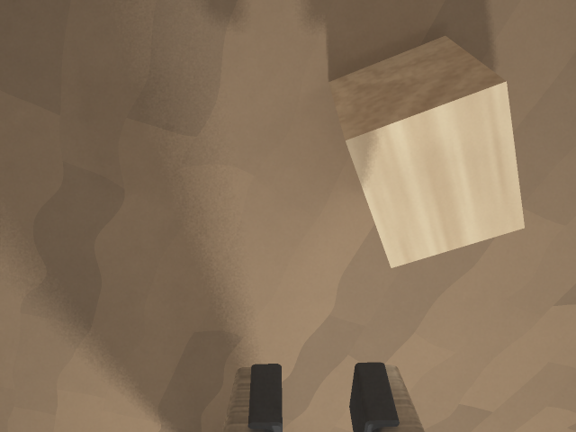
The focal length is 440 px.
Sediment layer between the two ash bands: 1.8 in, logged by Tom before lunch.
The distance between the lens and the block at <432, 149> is 5.1 in.
